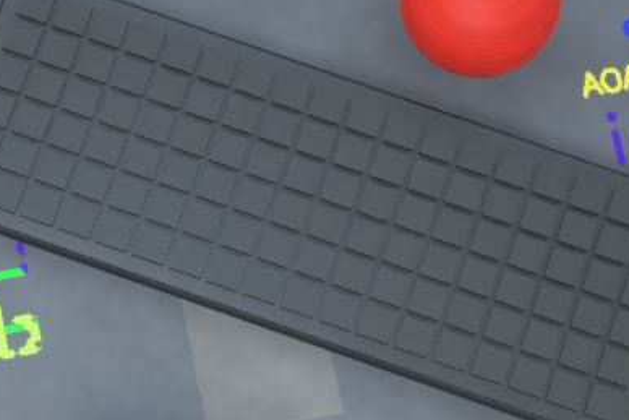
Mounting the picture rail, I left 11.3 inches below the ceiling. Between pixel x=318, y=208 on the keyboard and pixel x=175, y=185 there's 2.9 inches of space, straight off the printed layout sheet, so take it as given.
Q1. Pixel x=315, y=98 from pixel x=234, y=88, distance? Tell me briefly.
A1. Straight line: 1.7 inches.

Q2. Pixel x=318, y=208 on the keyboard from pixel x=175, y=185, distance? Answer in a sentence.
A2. I get 2.9 inches.

